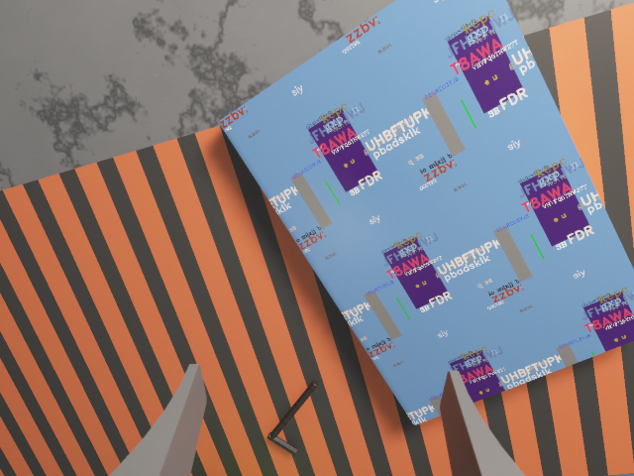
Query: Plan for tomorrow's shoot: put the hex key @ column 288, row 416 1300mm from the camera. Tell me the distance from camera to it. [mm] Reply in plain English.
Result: It's about 314mm away.
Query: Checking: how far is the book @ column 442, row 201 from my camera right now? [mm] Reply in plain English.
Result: Around 238mm.
